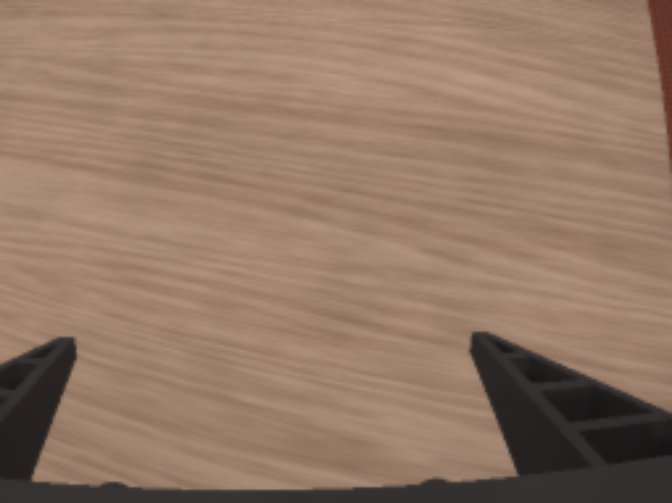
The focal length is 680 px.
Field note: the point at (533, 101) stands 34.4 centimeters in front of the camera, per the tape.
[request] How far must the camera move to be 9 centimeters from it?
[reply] 25.4 centimeters
